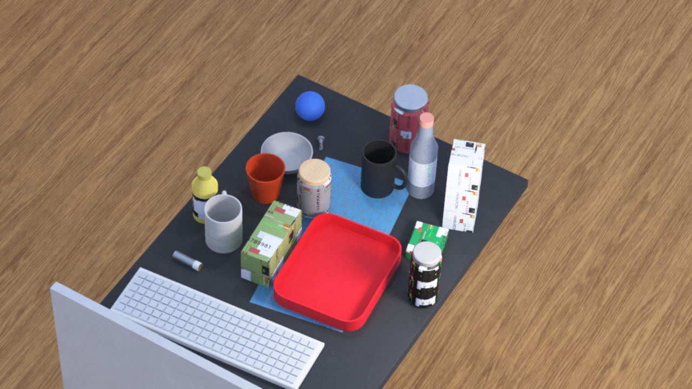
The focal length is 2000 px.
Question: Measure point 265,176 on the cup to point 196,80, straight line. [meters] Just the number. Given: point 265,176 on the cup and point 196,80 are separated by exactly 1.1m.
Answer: 1.1

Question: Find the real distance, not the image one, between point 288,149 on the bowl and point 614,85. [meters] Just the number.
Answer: 1.3

